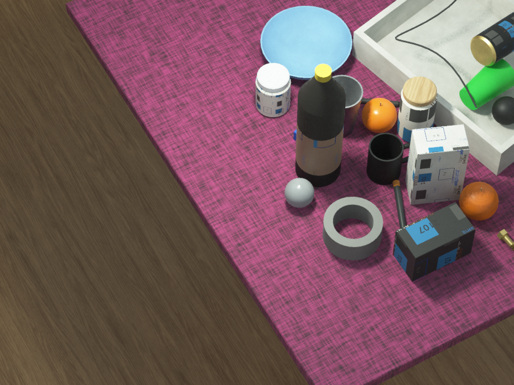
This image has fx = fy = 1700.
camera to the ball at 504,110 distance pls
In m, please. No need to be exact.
That's 3.3 meters.

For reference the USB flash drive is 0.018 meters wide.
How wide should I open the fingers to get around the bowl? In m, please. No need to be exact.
Approximately 0.2 meters.

